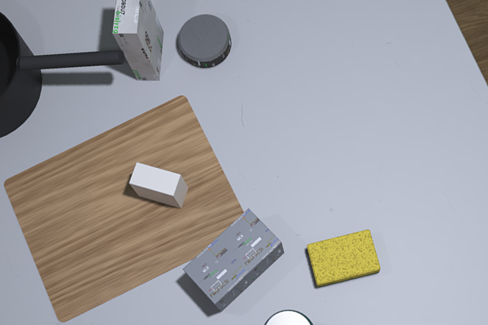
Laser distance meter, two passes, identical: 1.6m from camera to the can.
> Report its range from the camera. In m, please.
The camera is 1.6m from the can.
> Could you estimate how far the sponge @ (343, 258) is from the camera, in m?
That's 1.46m.
